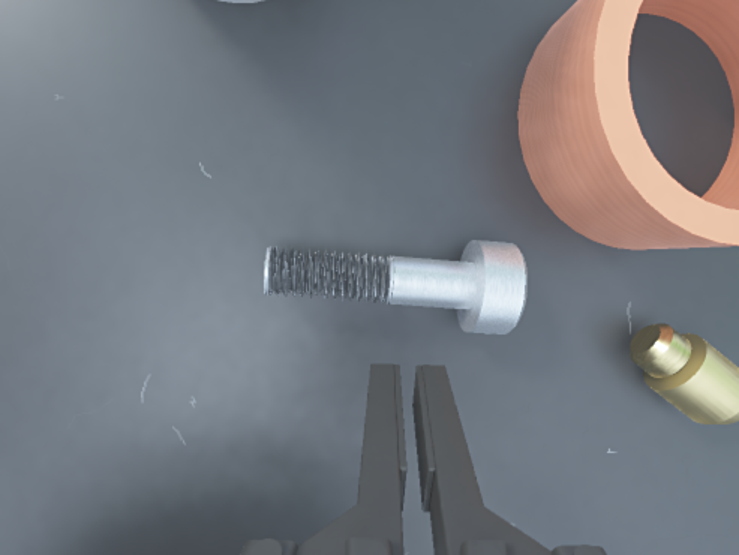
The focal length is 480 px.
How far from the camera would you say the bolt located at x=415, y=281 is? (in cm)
14.9 centimetres
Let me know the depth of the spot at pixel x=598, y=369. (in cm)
18.1 centimetres
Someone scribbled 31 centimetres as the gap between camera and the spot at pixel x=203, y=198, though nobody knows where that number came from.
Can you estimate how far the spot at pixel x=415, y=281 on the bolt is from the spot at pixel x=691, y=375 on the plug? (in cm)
10 centimetres
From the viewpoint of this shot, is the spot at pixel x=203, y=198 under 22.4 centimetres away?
yep
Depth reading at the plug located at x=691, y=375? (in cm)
16 centimetres
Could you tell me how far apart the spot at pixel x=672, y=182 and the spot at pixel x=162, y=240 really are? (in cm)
15.5 centimetres
